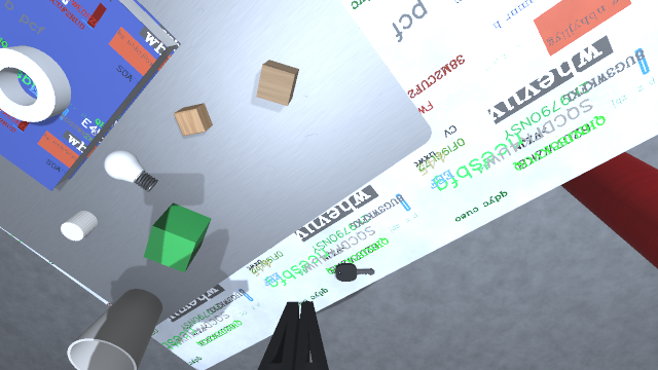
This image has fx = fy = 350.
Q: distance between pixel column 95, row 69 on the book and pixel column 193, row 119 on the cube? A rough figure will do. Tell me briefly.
I get 9 cm.

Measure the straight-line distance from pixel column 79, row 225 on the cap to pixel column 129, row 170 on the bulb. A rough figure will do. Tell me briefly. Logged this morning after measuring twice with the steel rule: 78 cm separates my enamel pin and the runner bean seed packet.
About 10 cm.

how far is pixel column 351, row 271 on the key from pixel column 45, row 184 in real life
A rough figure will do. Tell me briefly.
I get 34 cm.

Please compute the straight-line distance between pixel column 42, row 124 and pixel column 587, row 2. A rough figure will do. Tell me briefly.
About 49 cm apart.

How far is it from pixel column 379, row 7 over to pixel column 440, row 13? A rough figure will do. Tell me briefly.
Roughly 5 cm.

